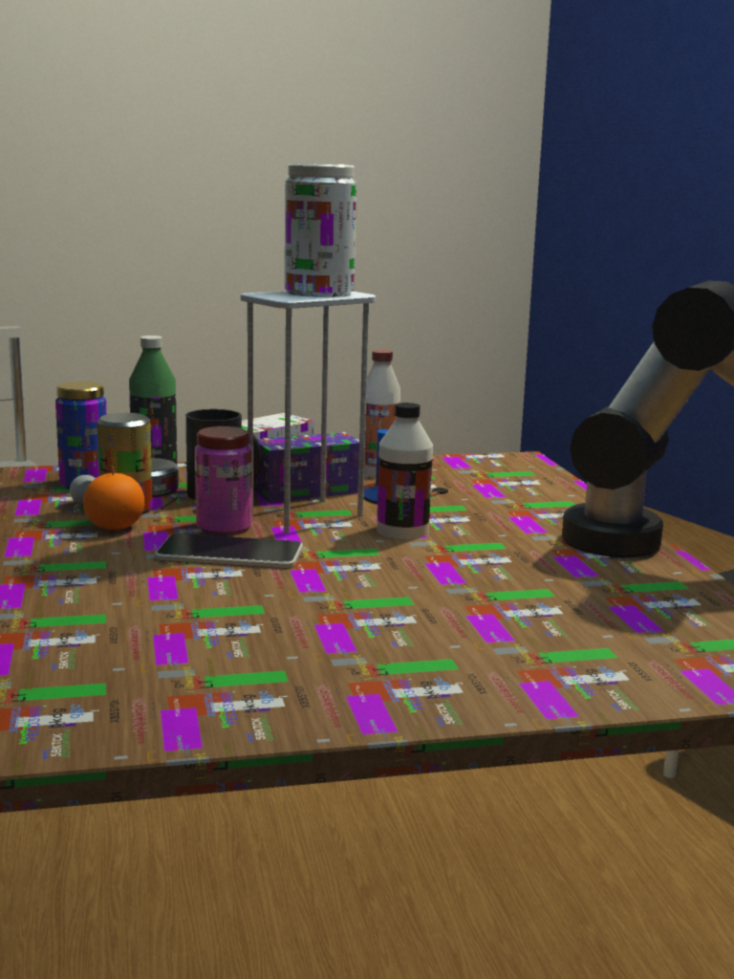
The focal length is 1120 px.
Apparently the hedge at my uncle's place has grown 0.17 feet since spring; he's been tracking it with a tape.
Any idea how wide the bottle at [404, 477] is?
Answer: Approximately 0.2 feet
